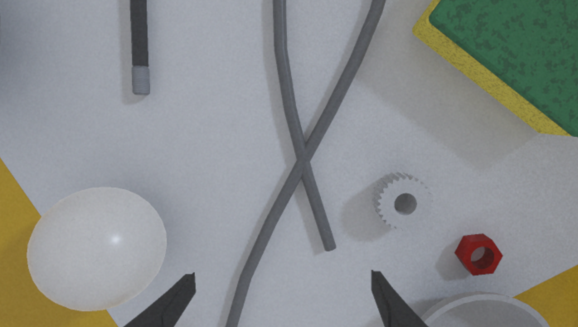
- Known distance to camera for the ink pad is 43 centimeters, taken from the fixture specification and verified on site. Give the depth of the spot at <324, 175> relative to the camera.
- roughly 19.2 centimeters
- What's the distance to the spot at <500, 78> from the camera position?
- roughly 15.6 centimeters
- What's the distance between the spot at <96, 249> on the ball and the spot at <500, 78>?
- roughly 18.7 centimeters
